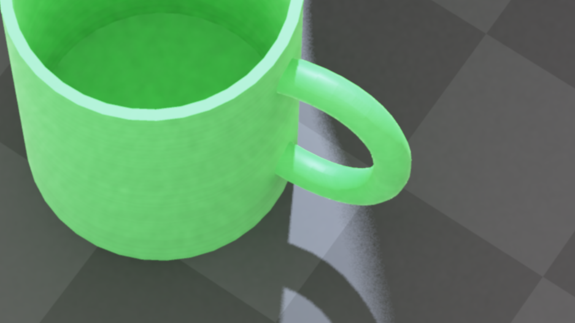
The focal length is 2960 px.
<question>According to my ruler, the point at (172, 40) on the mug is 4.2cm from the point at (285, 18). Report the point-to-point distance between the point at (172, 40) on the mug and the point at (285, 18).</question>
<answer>4.2cm</answer>
